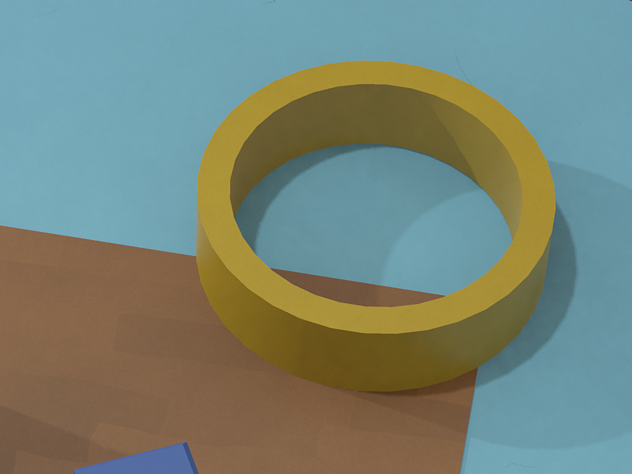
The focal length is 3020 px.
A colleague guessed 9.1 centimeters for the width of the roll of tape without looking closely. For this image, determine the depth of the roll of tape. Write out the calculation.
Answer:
Real size ≈ 9.1 cm
Endpoints: (196, 221), (551, 230)
Size in the image = sqrt((551 - 196)^2 + (230 - 221)^2) = 355 px
Depth = focal length * real size / size in the image = 3020 * 9.1 / 355 = 77.4 cm
